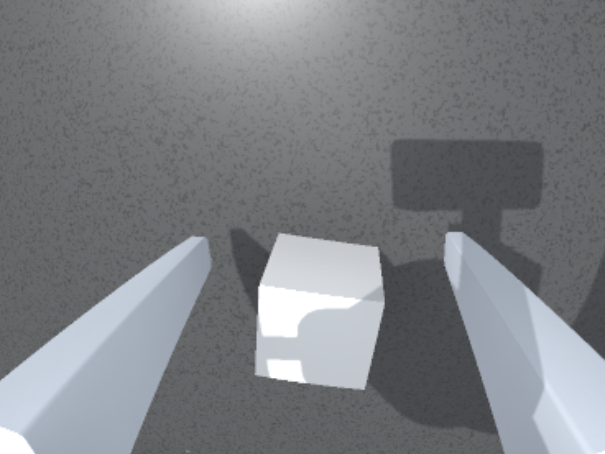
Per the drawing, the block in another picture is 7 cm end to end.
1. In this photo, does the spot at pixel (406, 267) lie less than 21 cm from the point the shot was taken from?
yes
